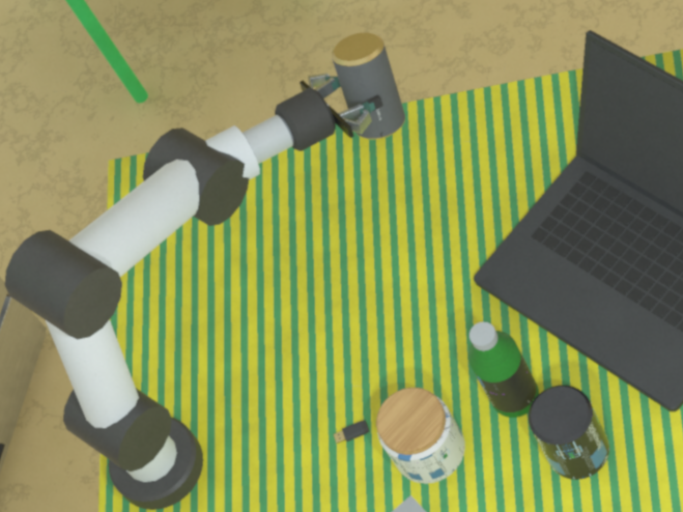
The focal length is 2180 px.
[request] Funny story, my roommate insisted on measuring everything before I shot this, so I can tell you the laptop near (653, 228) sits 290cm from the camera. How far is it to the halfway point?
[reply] 145cm.
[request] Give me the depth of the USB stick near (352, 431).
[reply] 289cm.
